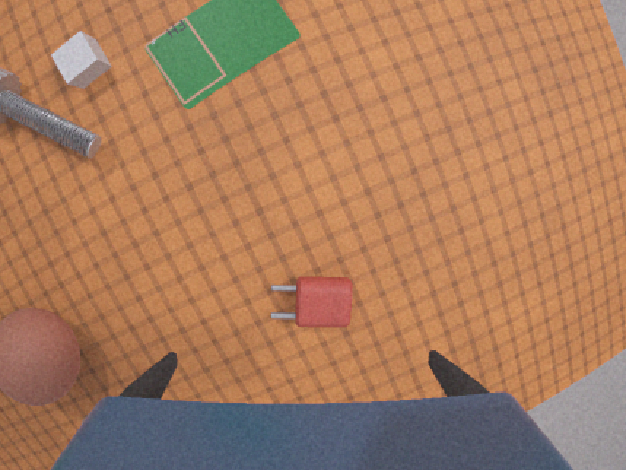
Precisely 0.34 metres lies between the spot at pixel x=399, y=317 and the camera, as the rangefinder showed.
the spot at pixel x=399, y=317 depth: 0.34 metres
